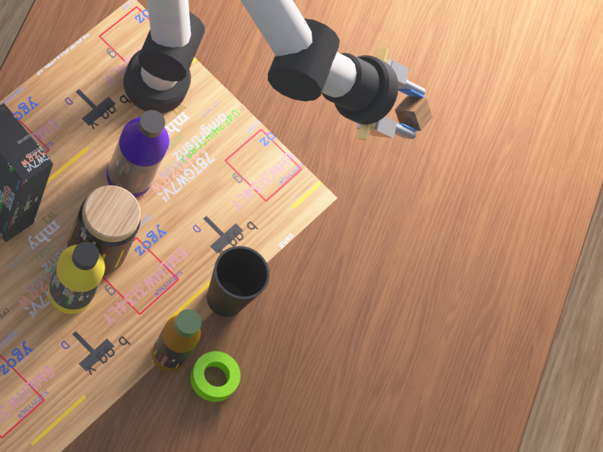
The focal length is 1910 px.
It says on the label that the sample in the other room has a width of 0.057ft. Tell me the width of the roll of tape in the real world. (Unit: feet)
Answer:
0.2
